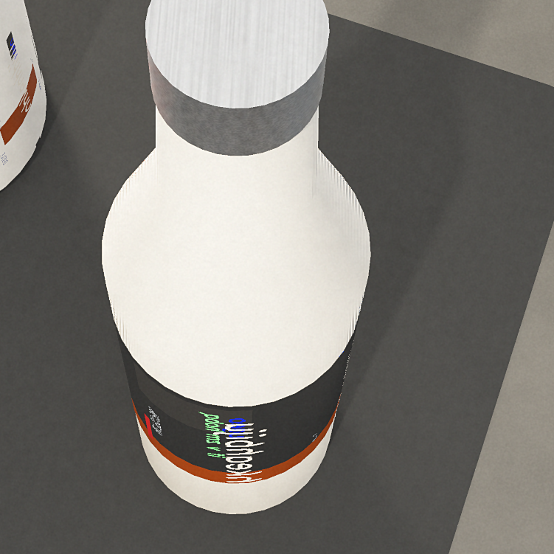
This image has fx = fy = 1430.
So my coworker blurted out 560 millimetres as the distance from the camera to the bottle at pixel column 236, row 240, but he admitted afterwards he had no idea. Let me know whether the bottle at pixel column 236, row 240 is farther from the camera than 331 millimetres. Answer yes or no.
no
